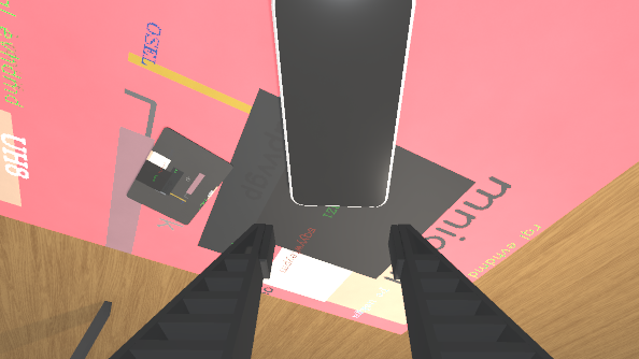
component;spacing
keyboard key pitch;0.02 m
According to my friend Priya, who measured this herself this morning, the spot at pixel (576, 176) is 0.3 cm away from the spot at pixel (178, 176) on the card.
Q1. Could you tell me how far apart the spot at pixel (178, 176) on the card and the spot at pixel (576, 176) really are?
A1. About 0.3 m, going by the photo. Is 0.3 cm a typo?

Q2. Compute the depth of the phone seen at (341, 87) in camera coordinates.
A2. About 0.2 m.

